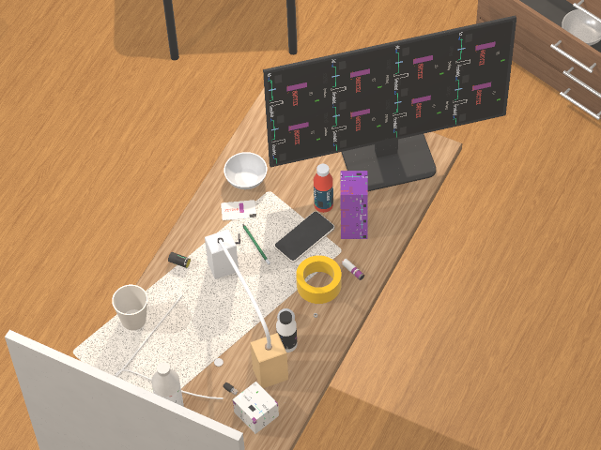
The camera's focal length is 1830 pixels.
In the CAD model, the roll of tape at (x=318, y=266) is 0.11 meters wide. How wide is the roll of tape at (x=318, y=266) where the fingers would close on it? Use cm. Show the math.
Physical size = 11.0 cm (from the question)
So the width is 11.0 cm.
